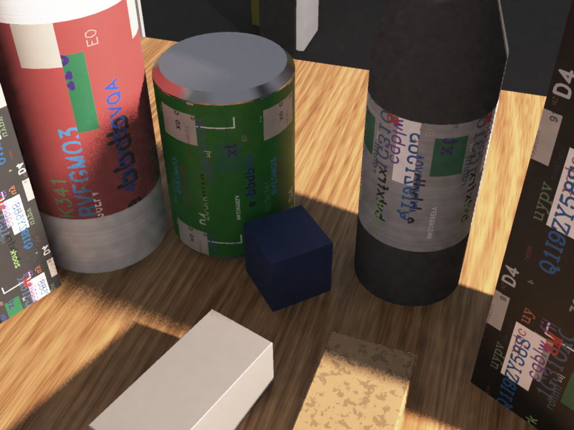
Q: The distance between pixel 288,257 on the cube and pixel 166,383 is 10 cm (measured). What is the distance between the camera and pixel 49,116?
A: 36 cm
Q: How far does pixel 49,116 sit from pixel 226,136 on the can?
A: 9 cm
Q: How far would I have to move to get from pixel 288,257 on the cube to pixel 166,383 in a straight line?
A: 10 cm
